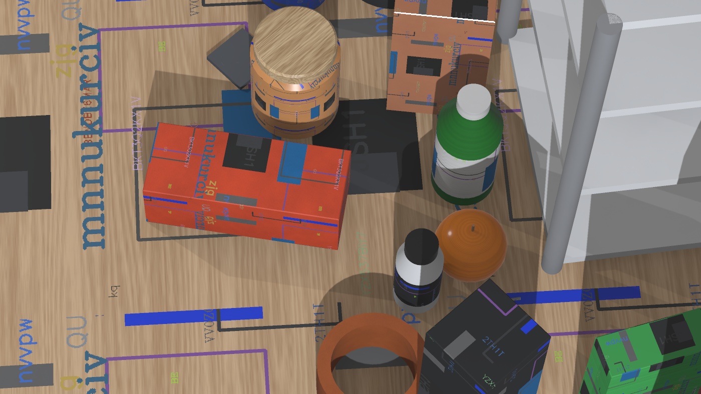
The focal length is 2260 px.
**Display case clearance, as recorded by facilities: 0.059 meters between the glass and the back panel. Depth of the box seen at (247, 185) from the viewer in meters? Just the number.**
2.04

